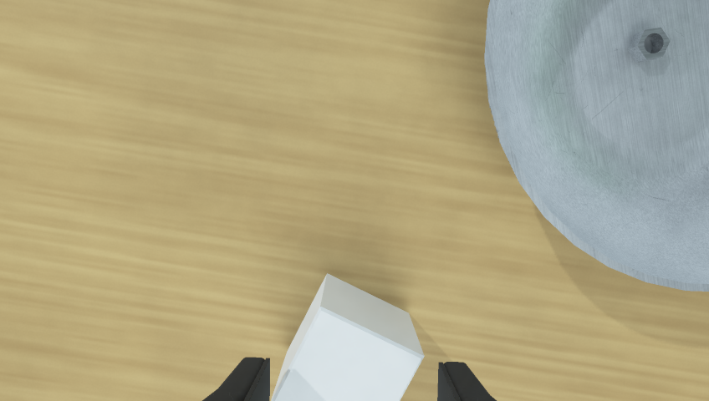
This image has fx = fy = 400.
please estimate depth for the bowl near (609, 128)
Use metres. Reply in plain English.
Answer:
Approximately 0.189 meters.
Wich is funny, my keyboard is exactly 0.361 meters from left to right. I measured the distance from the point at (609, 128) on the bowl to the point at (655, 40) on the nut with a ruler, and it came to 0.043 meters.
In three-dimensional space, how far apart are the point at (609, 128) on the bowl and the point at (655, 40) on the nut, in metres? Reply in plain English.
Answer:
Straight line: 0.043 meters.
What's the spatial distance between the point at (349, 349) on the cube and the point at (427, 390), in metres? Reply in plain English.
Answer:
0.077 meters
